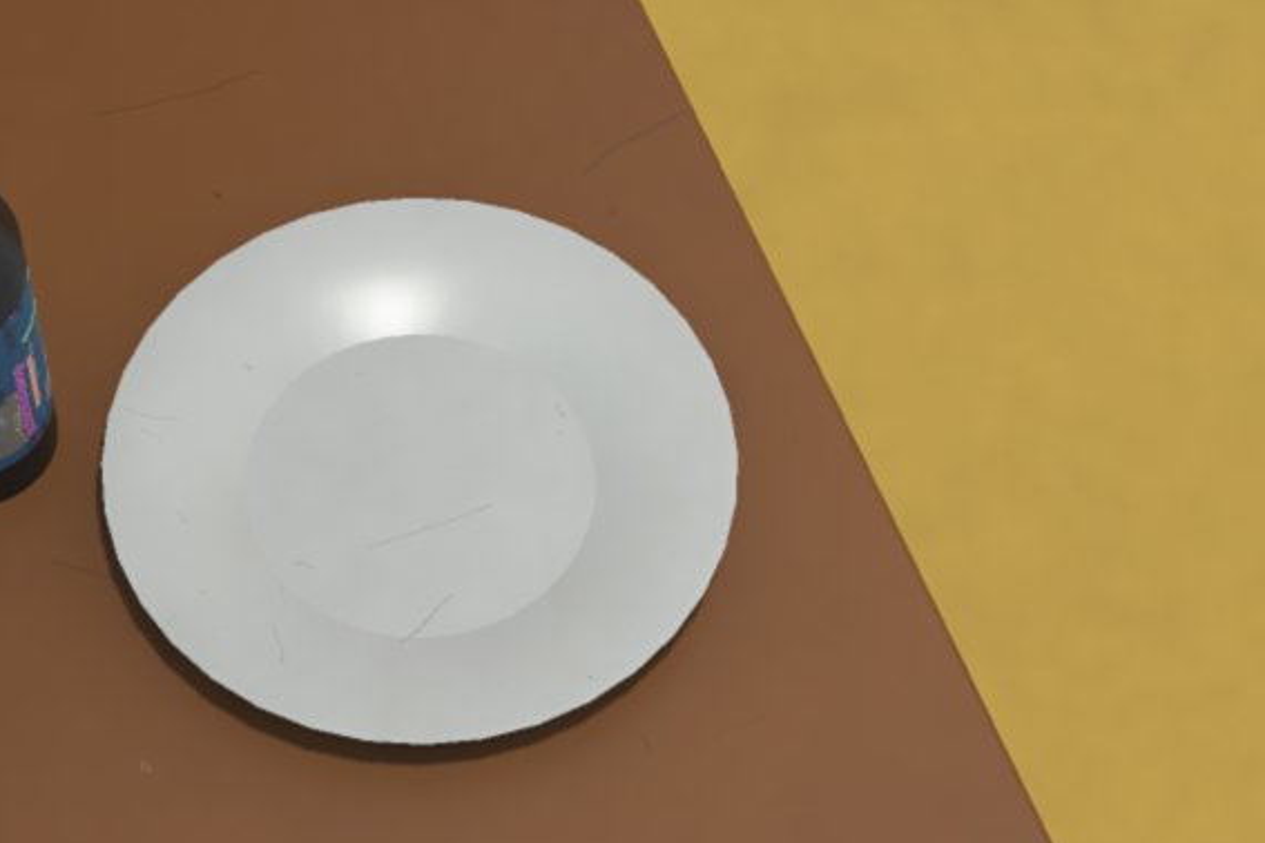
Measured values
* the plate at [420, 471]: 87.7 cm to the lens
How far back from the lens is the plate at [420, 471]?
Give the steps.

Distance = 87.7 cm (given)
There's nothing to calculate: the depth is 87.7 cm.
